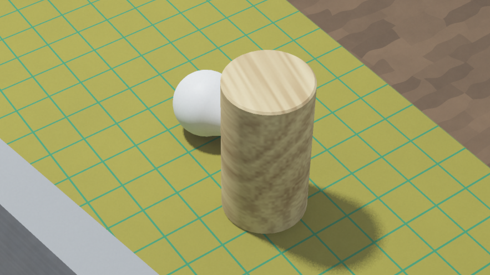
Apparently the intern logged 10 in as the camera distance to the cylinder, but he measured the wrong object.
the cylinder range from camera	13.4 in
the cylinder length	2.8 in
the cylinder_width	1.3 in
